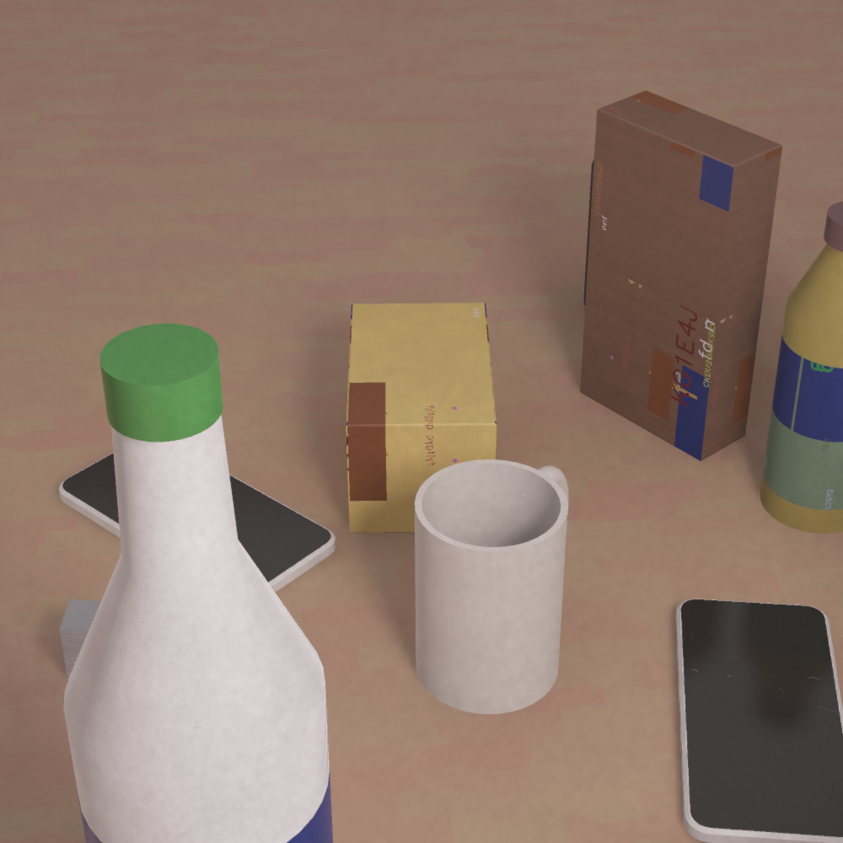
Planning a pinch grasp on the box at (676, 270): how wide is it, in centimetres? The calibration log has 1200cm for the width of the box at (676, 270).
That 1200cm doesn't fit this picture. I'd estimate 9.8cm.

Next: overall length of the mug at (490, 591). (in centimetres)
Approx. 11.3cm.

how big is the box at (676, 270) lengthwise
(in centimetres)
Approx. 17.9cm.

